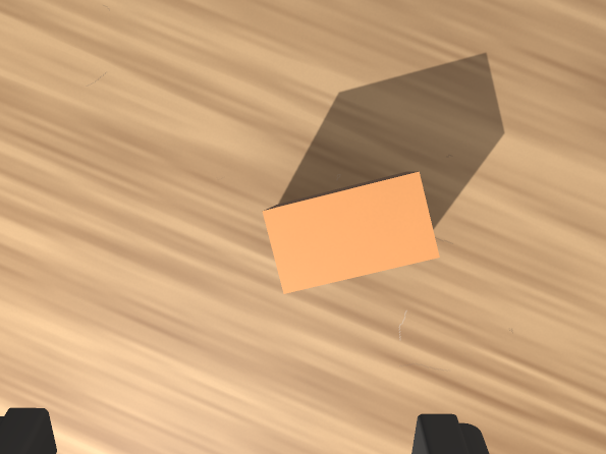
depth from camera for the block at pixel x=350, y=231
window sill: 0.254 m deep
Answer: The camera is 0.179 m from the block at pixel x=350, y=231.
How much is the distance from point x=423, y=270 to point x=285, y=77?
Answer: roughly 0.087 m
